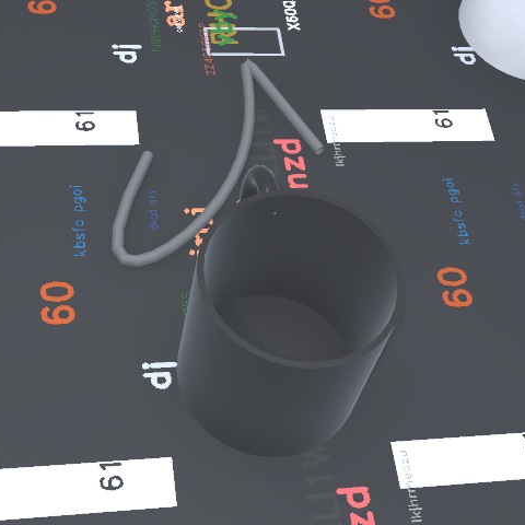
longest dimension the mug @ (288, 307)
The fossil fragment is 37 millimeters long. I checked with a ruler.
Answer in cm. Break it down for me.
Depth: about 53.7 cm
Edges: (220, 440), (339, 201)
Apparent span = sqrt((339 - 220)^2 + (440 - 201)^2) = 267 px
Focal length: about 1150 px
Real span = depth * apparent span / focal length = 53.7 * 267 / 1150 = 12.5 cm
